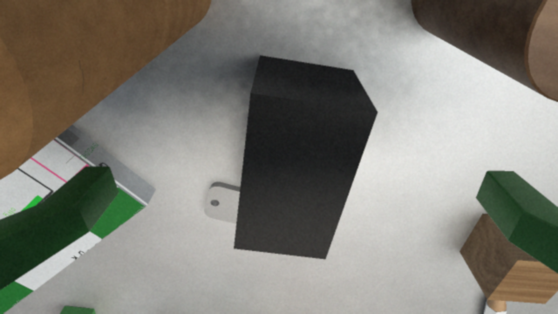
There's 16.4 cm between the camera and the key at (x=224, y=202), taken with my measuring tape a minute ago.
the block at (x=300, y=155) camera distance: 10.4 cm
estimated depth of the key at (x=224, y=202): 16.4 cm
